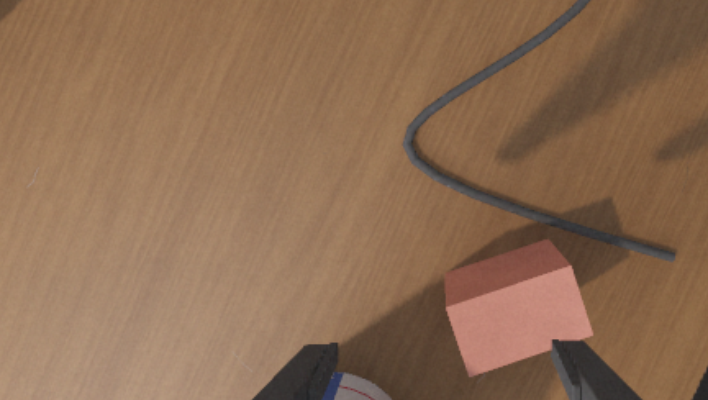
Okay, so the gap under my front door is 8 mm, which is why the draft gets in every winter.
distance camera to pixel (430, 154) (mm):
236
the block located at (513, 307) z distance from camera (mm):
198
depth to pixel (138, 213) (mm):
264
